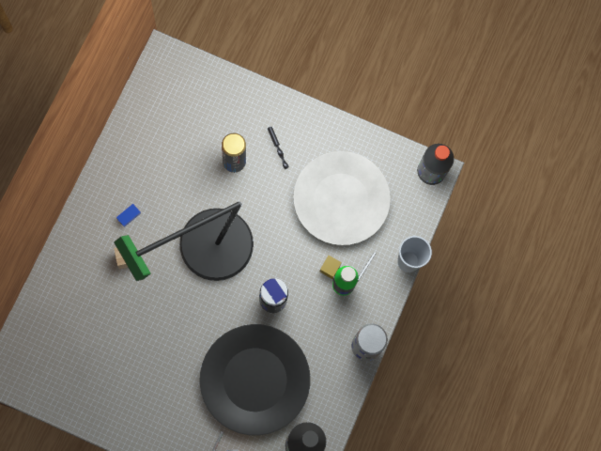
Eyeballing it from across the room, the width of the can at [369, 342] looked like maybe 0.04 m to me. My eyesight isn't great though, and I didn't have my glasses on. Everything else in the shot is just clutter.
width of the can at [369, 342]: 0.06 m.
